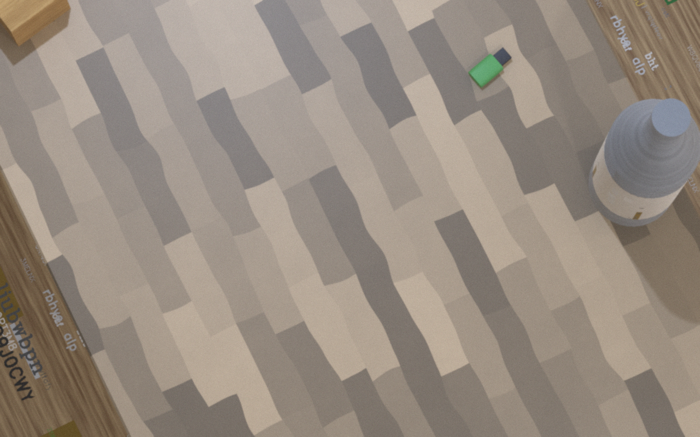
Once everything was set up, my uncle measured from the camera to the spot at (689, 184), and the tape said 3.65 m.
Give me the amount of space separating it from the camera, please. From what you told me, 3.65 m.
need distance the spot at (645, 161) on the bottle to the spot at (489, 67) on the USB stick I get 0.29 m.
